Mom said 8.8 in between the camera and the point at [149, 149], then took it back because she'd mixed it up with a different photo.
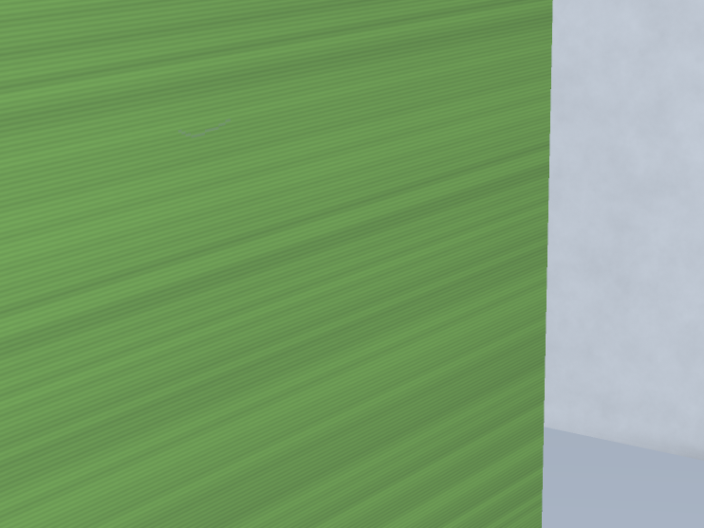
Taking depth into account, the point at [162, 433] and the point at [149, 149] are 1.2 in apart.
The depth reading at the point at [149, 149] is 6.8 in.
